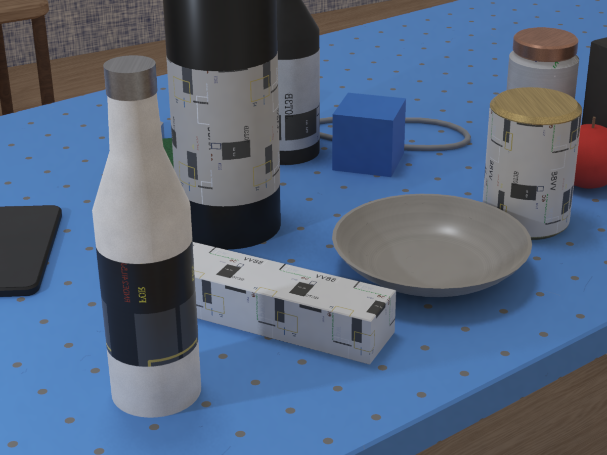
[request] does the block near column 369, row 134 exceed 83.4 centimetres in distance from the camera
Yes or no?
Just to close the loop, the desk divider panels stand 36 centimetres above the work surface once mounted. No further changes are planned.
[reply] yes
